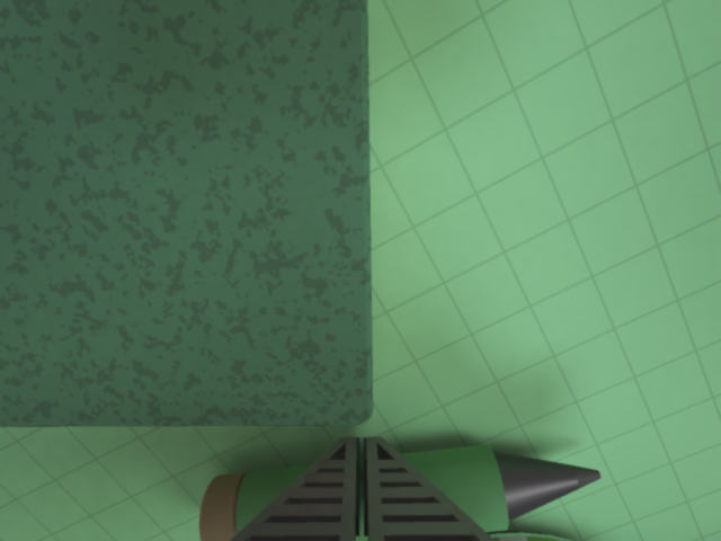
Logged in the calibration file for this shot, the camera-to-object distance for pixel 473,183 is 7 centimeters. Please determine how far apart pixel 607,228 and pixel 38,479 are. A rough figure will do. 13 centimeters
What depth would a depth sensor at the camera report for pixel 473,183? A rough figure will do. 7 centimeters
